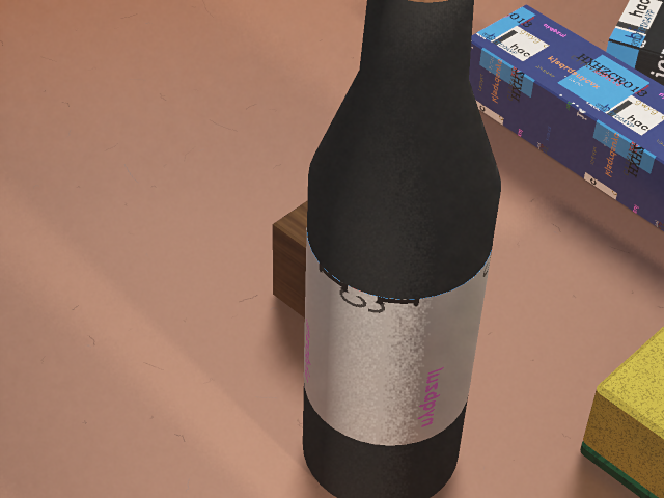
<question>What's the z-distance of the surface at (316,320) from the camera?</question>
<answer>The depth of the surface at (316,320) is 443 mm.</answer>
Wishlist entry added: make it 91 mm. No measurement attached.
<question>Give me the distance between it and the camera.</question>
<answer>The surface at (316,320) sits 443 mm from the camera.</answer>
